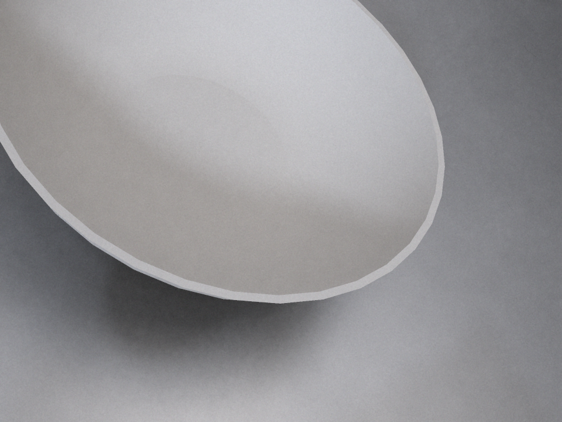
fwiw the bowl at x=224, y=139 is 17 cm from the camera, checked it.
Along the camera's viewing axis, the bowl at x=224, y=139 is 17 cm out.
